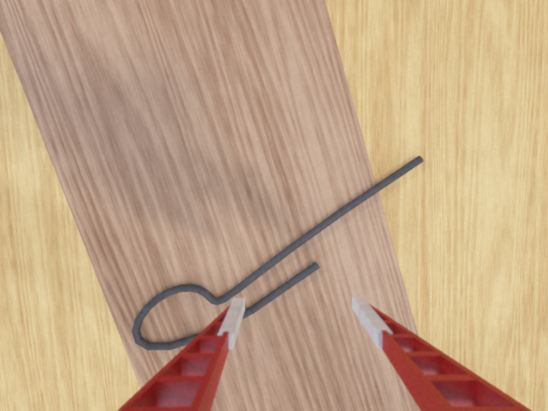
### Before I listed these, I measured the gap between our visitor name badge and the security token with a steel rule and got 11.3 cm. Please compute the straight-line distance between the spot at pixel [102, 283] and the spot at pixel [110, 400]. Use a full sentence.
Between the spot at pixel [102, 283] and the spot at pixel [110, 400], the distance is 11.6 cm.

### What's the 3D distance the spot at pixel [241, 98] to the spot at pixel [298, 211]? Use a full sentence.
Measured in 3D, the distance from the spot at pixel [241, 98] to the spot at pixel [298, 211] is 11.2 cm.

